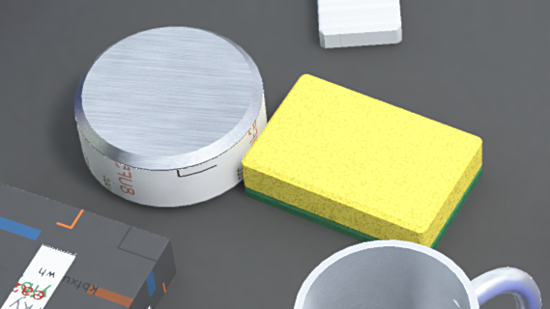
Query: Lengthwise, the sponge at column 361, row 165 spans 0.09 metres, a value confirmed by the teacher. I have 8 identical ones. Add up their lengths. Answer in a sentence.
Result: That comes to 0.72 metres.
